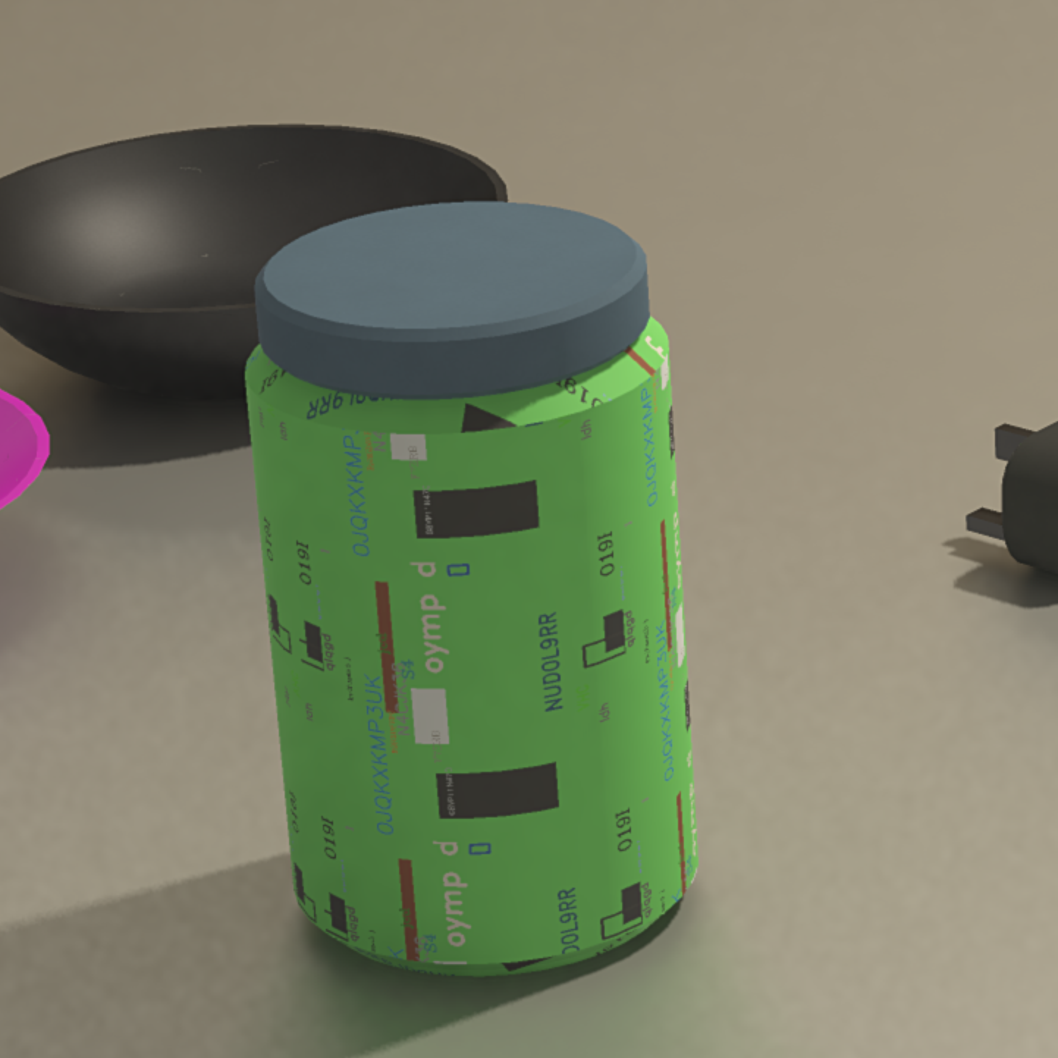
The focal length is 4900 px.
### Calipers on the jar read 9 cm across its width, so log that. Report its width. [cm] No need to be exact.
9 cm

